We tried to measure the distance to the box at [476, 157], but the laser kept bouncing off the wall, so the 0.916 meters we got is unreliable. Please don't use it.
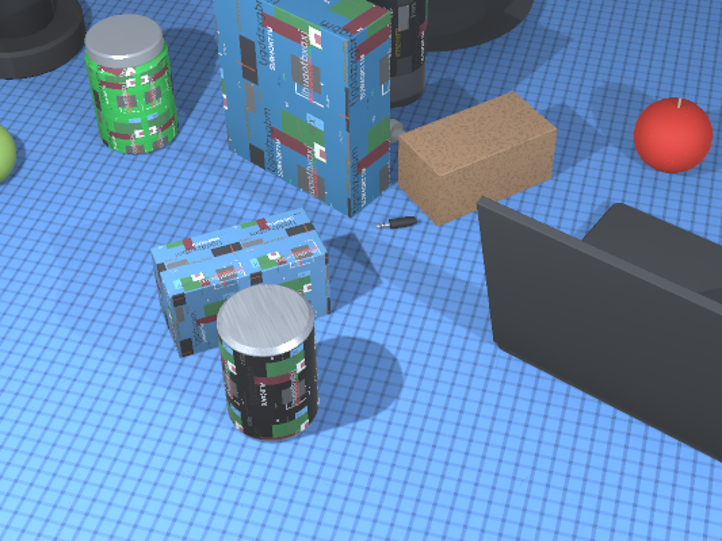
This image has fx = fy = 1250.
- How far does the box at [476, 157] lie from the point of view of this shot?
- Roughly 1.144 meters
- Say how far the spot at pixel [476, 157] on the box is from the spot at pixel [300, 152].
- Roughly 0.166 meters
